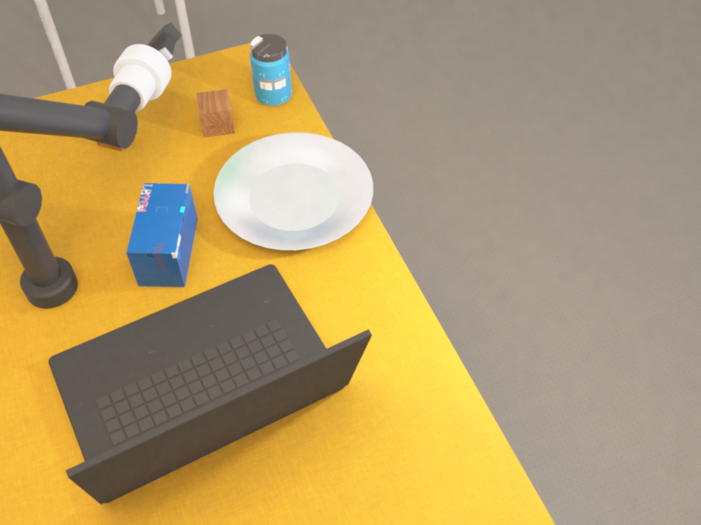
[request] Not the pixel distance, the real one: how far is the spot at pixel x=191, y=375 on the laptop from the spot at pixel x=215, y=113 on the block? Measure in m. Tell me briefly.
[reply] Close to 0.475 m.
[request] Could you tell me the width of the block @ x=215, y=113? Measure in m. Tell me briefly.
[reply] Roughly 0.052 m.
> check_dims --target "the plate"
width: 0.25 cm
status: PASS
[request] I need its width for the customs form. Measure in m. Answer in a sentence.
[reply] I think there's been a mix-up: it looks like 0.25 m, not 0.25 cm.
